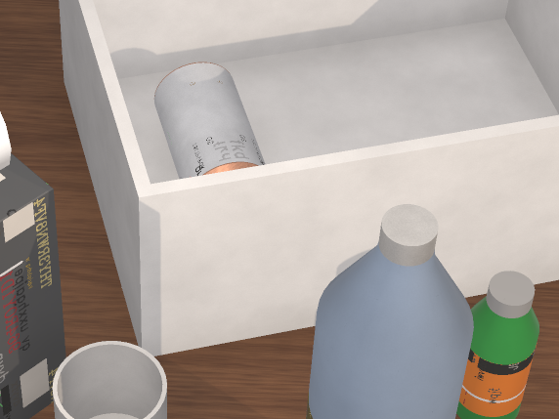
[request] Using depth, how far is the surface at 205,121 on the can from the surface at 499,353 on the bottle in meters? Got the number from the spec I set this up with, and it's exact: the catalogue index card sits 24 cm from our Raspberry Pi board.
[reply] I'd say 0.305 meters.
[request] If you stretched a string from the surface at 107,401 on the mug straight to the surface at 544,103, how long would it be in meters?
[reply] 0.476 meters or so.
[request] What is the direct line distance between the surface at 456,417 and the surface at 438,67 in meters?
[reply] Close to 0.361 meters.
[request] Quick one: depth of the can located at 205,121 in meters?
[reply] Close to 1.277 meters.
